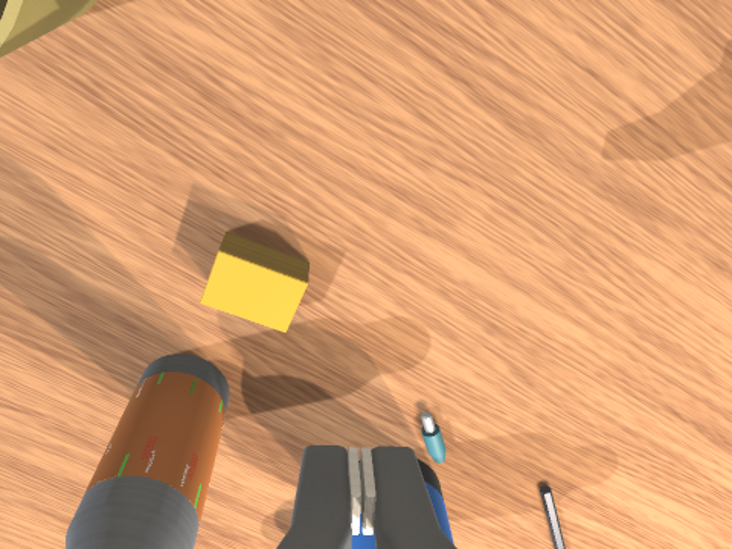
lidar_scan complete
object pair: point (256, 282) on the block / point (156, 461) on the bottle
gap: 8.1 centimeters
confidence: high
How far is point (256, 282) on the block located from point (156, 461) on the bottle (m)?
0.081 m
